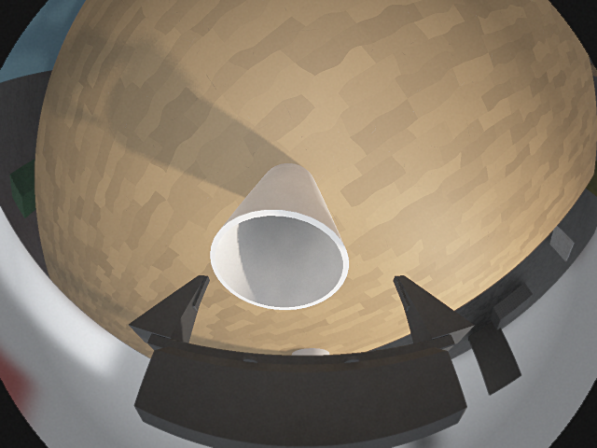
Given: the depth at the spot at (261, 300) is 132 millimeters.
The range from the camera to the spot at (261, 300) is 132 millimeters.
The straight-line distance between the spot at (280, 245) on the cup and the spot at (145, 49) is 239 millimeters.
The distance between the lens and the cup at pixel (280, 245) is 175 millimeters.
